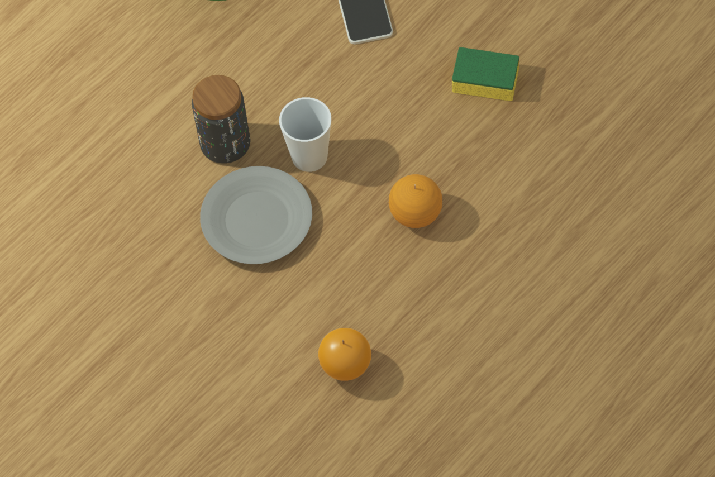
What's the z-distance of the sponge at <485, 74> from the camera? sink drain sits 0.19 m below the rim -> 3.21 m
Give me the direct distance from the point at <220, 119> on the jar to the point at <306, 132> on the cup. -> 0.16 m
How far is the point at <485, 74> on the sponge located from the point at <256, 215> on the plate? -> 0.4 m
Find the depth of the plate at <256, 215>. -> 3.15 m
